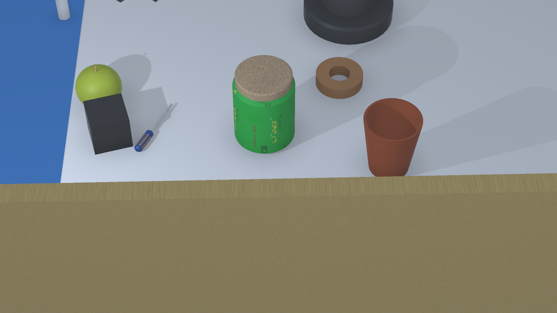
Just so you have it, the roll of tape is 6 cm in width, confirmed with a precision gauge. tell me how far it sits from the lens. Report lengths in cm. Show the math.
Real size = 6.0 cm (your figure)
Edges: (316, 78), (362, 78)
Apparent size = 362 - 316 = 46 px
Focal length ≈ 1160 px
Distance from the camera = focal length * real size / apparent size = 1160 * 6.0 / 46 = 151.3 cm
